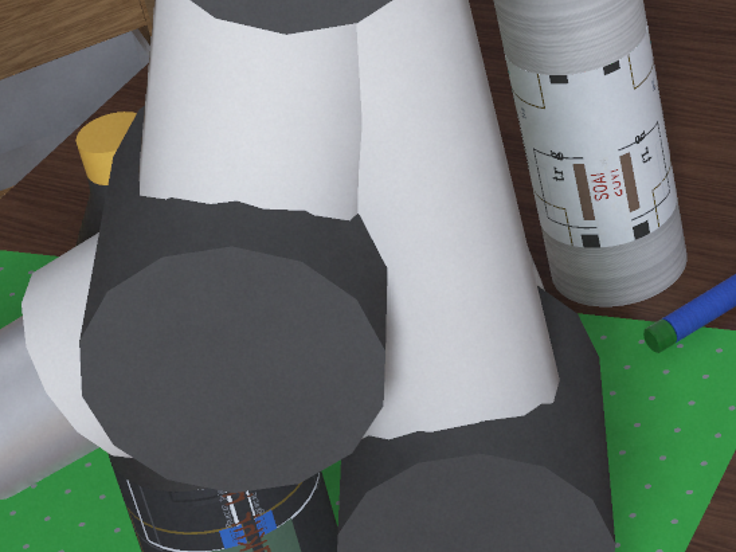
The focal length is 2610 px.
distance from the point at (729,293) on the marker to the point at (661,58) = 10.7 in
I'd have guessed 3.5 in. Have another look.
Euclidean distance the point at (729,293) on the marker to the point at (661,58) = 10.7 in
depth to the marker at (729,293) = 54.5 in
